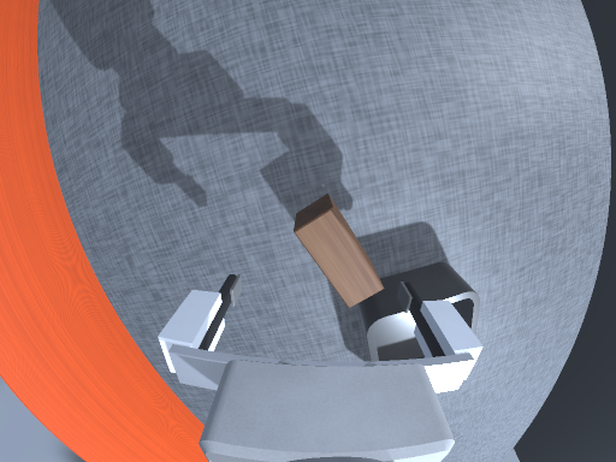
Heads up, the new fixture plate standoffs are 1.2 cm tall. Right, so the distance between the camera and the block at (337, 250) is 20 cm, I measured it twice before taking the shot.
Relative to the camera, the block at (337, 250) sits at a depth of 20 cm.
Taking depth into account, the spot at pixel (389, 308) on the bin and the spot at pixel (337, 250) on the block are 7 cm apart.
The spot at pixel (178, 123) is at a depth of 22 cm.
